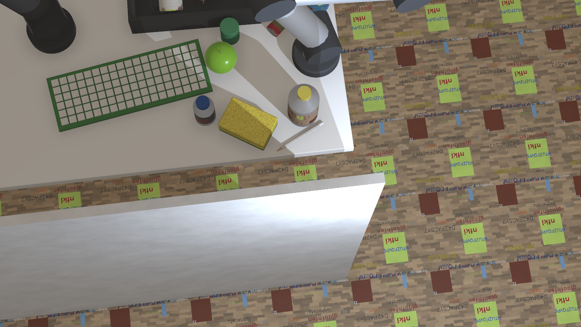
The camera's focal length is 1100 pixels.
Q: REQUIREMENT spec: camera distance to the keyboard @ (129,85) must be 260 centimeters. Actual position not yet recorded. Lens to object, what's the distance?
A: 252 centimeters
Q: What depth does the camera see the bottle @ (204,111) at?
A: 243 centimeters
